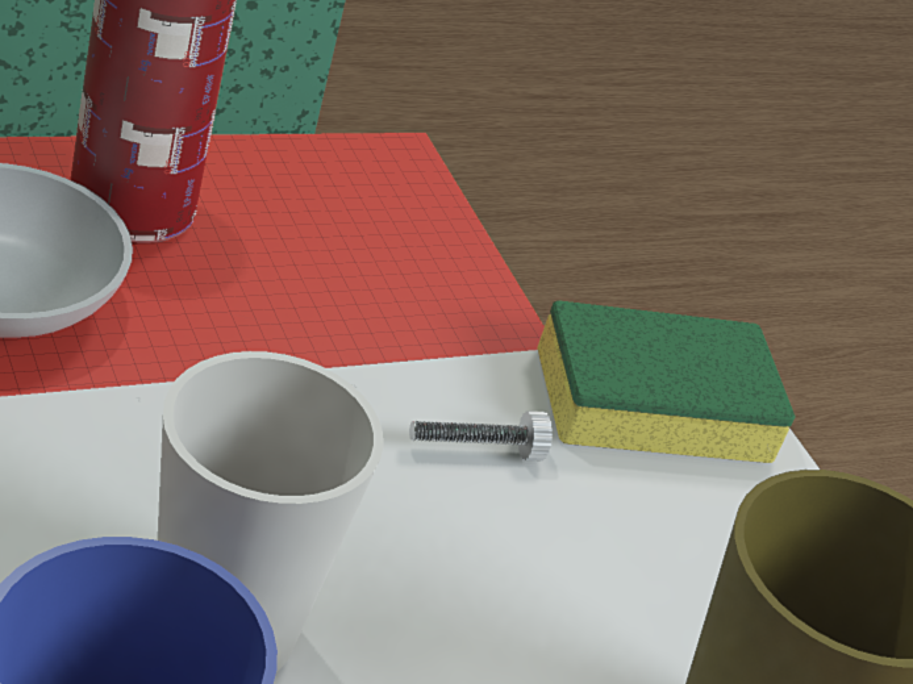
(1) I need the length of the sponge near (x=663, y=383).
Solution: 9.9 centimetres.
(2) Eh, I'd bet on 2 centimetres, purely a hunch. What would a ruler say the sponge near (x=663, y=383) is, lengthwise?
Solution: 9.9 centimetres.
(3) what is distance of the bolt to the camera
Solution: 71.1 centimetres.
